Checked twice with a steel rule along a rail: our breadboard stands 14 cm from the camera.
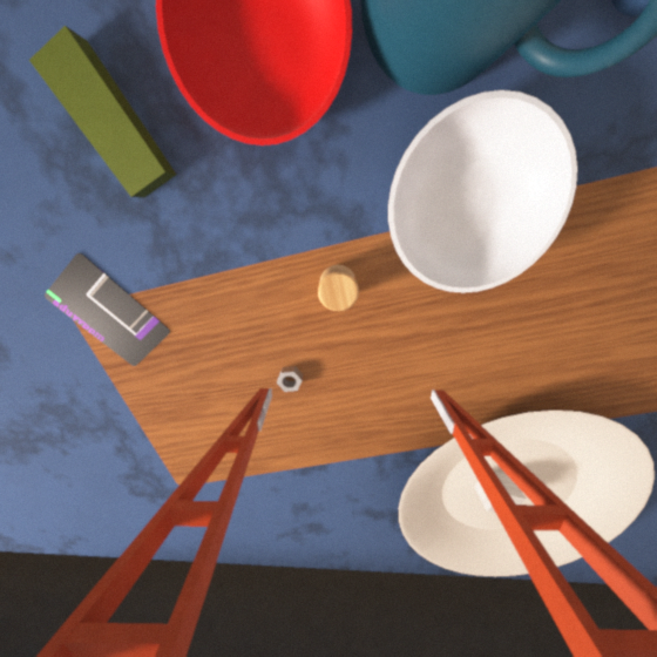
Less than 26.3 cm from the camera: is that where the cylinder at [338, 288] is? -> Yes
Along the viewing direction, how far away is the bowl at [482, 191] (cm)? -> 18.7
